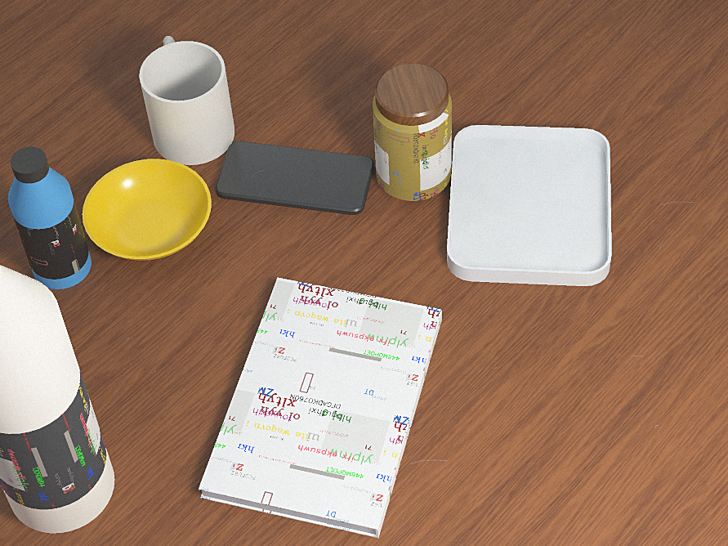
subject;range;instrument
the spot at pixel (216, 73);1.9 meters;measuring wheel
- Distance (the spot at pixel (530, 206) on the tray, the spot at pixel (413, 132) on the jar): 0.18 meters
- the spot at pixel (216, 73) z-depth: 1.9 meters
